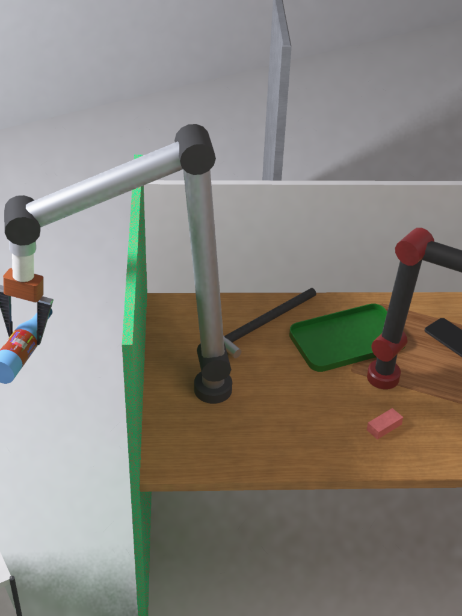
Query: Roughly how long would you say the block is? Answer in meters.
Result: 0.09 metres
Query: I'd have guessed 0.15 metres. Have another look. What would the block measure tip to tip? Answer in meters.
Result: 0.09 metres
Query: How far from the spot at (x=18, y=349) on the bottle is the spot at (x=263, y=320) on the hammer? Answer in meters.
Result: 0.7 metres
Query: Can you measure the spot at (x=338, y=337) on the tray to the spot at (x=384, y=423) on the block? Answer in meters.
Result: 0.33 metres
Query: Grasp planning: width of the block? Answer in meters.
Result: 0.04 metres
